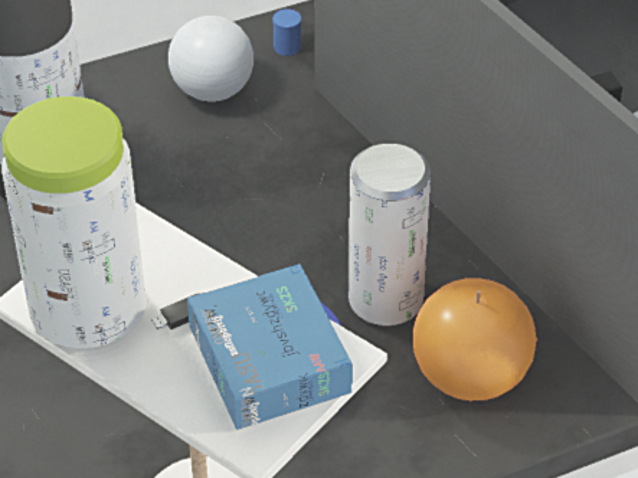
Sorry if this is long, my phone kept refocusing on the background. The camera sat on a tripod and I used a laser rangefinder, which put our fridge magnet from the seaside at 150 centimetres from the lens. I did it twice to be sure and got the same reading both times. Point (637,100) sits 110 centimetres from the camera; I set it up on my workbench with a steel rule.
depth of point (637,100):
110 centimetres.
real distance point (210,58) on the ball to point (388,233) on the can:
20.6 centimetres.
